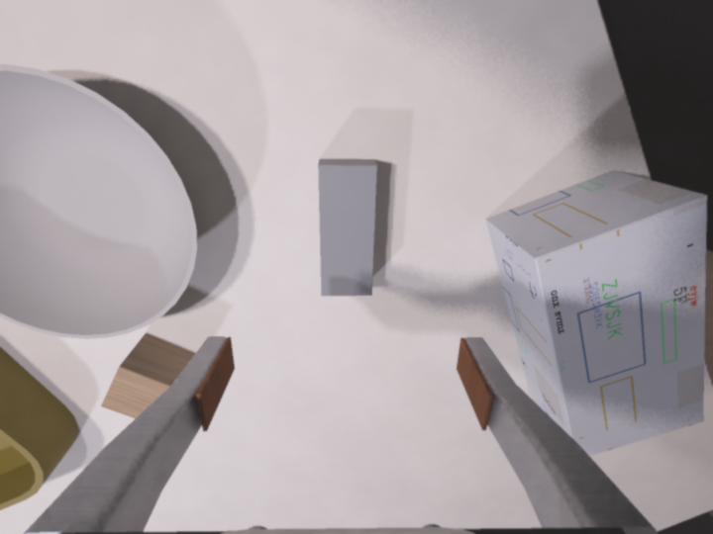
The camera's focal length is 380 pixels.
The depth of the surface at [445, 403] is 36 centimetres.
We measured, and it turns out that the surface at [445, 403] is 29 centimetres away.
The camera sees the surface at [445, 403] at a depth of 29 centimetres.
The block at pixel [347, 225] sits 20 centimetres from the camera.
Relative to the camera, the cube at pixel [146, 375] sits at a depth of 22 centimetres.
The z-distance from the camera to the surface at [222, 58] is 19 centimetres.
